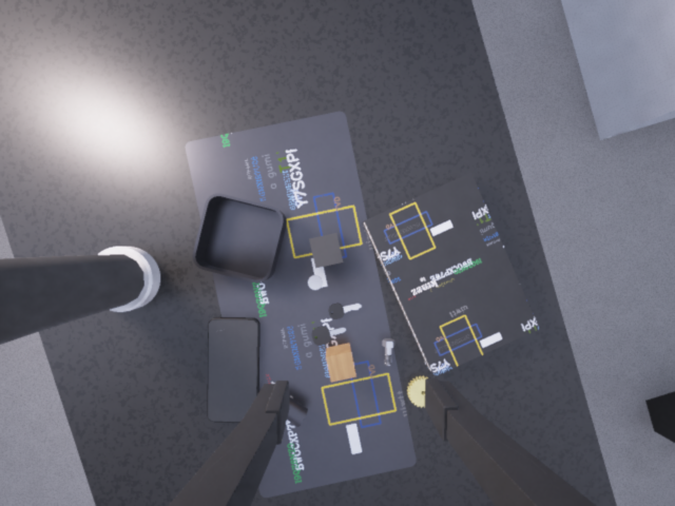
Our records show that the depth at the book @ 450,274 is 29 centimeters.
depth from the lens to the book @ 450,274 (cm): 29
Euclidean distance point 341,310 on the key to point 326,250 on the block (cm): 7
